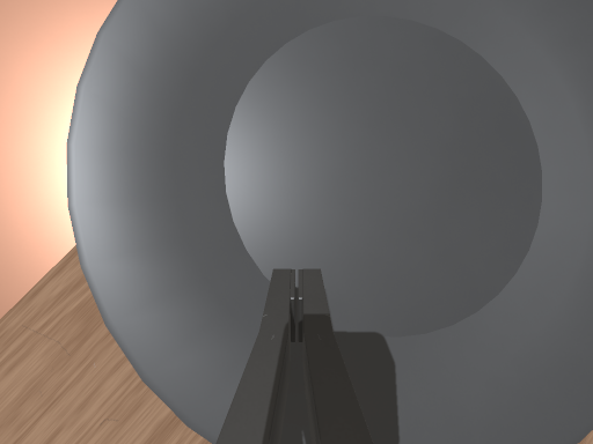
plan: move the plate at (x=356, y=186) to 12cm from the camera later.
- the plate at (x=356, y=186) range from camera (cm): 16
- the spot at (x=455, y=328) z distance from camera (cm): 16
